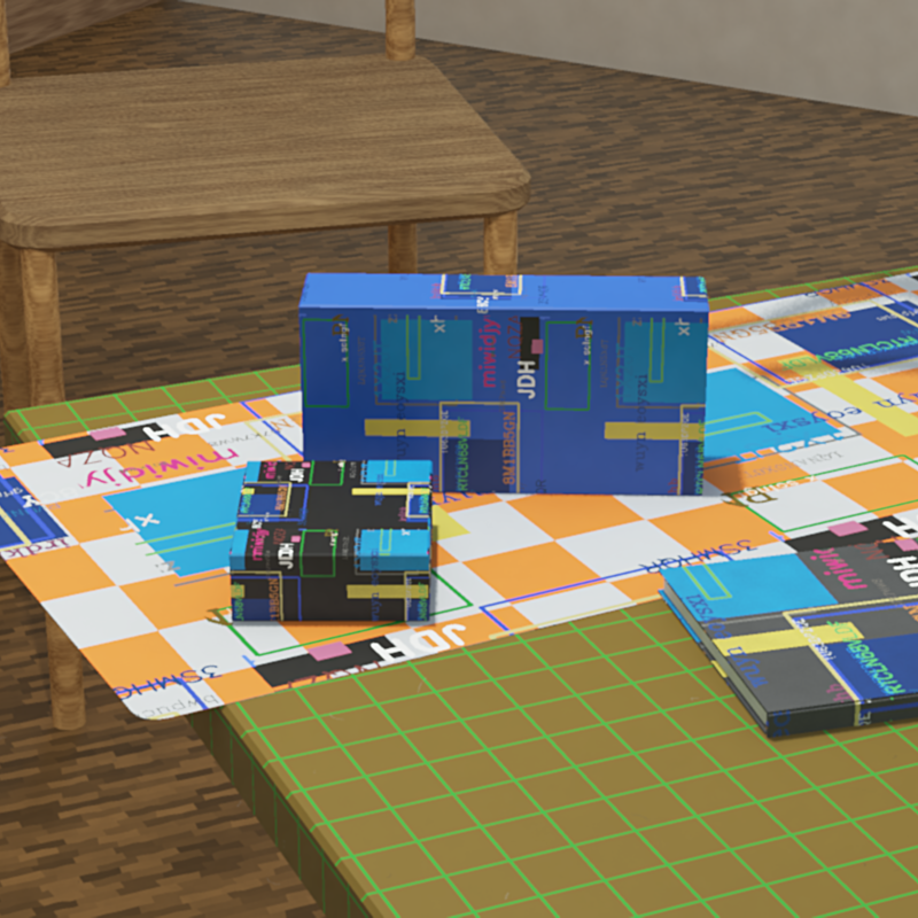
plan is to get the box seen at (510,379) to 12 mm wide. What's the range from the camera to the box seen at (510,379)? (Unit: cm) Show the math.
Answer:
Actual size ≈ 9.2 cm
Edge pixels: (501, 492), (504, 275)
Size in the image = √((504 − 501)² + (492 − 275)²) = 217 px
Focal length ≈ 2710 px
Depth = focal length × actual size / size in the image = 2710 × 9.2 / 217 = 114.9 cm
